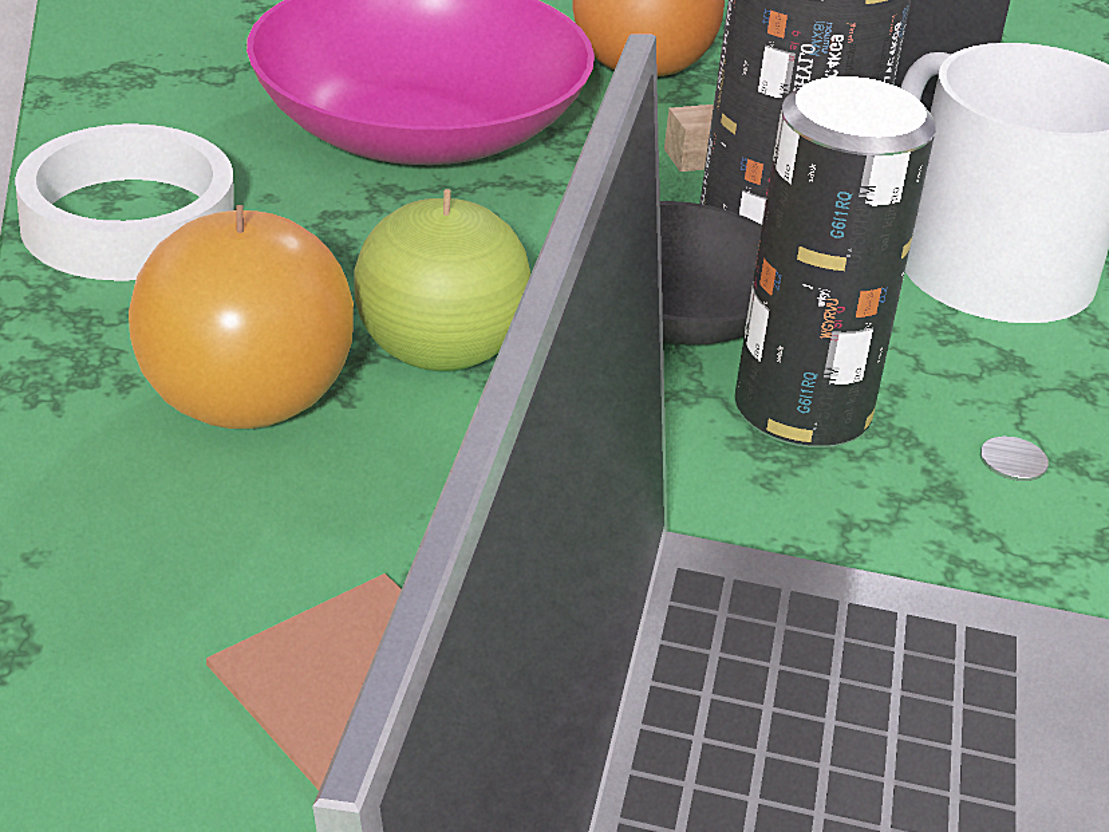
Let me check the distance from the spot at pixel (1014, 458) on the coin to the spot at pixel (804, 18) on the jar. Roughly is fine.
About 19 cm.

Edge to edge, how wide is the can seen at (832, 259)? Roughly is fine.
5 cm

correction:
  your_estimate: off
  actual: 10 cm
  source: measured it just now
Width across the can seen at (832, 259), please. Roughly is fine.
I'll go with the given 10 cm.

